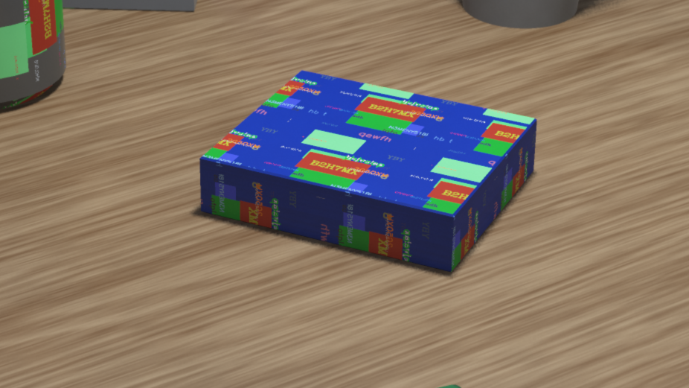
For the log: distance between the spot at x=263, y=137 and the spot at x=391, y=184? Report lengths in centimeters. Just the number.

6.6

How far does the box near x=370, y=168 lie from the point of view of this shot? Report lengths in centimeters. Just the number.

76.7

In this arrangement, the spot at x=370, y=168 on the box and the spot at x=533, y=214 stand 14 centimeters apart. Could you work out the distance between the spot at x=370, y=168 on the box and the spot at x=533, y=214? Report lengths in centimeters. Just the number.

14

